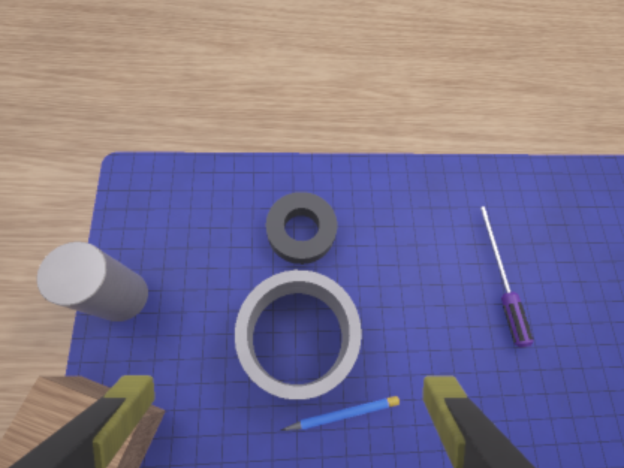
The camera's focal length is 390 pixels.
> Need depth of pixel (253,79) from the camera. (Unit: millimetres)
423 mm
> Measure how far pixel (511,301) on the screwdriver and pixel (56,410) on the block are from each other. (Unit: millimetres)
355 mm
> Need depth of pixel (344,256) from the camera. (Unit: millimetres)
357 mm
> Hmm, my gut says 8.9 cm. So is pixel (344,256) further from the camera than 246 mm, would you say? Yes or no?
yes
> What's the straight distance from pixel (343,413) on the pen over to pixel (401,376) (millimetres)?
59 mm
